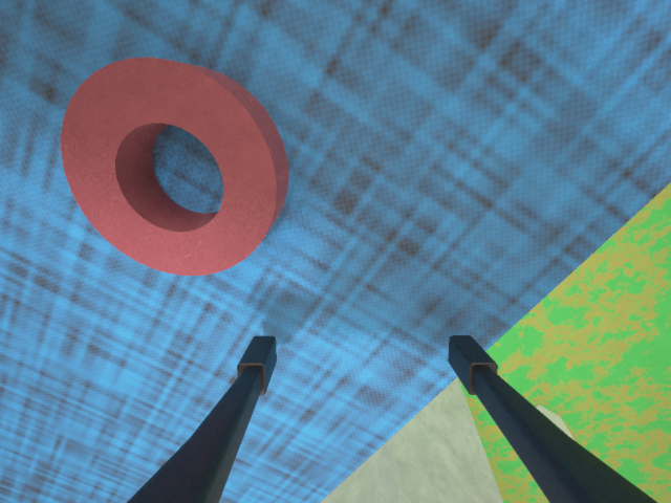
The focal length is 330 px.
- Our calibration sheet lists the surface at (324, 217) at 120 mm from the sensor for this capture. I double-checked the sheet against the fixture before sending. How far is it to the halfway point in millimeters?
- 60 mm
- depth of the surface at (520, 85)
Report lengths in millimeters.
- 99 mm
